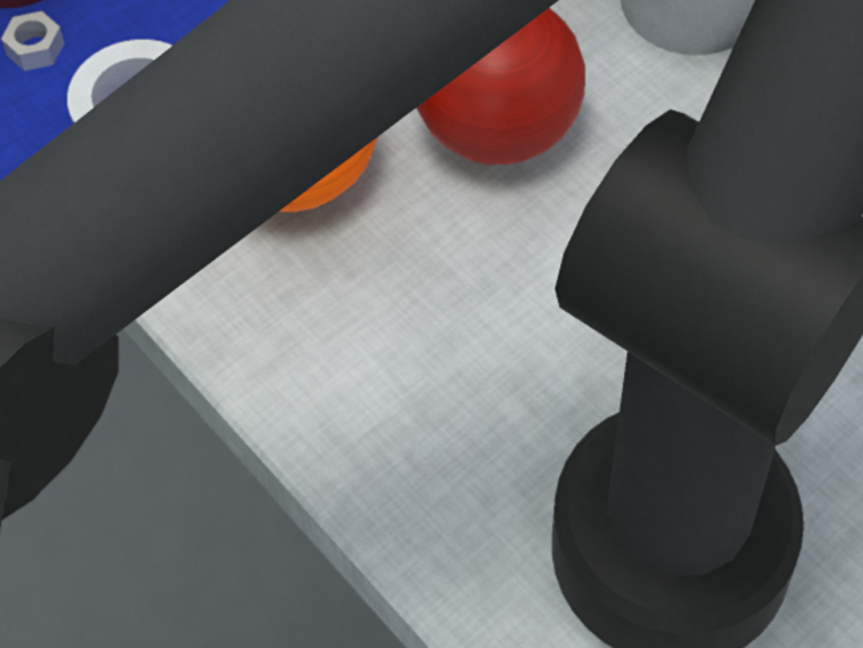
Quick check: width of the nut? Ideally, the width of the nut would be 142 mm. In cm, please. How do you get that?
Depth ≈ 68.4 cm
Opposite edges: (4, 47), (61, 34)
Size in pixels = sqrt((61 - 4)^2 + (47 - 34)^2) = 58 px
Focal length ≈ 1800 px
Physical size = depth * size in pixels / focal length = 68.4 * 58 / 1800 = 2.2 cm
